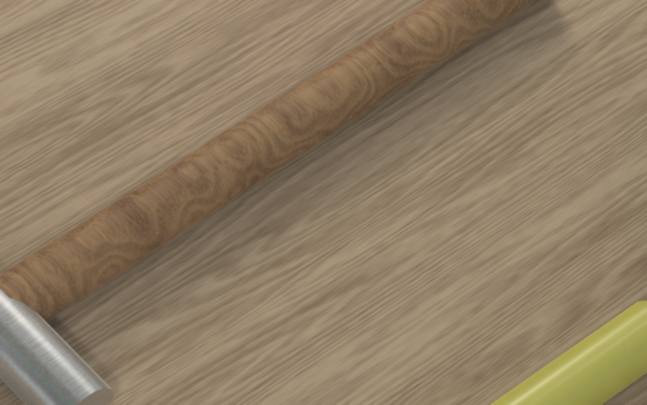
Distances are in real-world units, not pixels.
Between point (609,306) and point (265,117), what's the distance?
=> 15.9 centimetres
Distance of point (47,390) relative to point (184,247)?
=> 10.4 centimetres
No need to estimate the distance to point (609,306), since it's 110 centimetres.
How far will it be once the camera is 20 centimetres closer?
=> 90 centimetres
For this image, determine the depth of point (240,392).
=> 104.9 centimetres
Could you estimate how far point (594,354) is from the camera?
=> 105.3 centimetres
